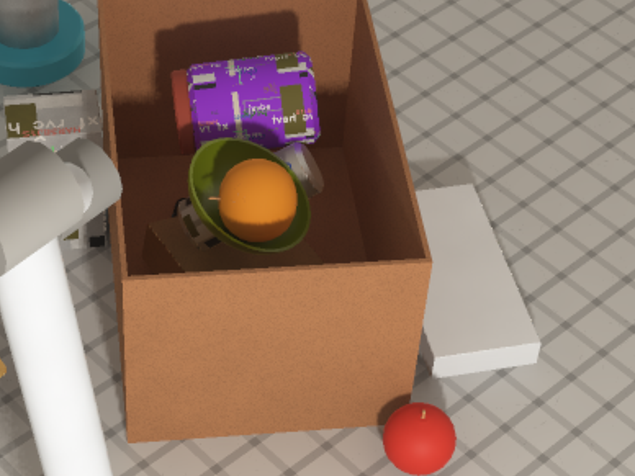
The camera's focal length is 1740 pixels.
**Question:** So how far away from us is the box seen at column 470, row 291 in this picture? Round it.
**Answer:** 1.7 meters

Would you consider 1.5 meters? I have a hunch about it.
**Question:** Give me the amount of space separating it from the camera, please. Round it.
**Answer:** 1.7 meters

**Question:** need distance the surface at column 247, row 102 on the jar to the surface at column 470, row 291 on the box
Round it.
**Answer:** 0.3 meters

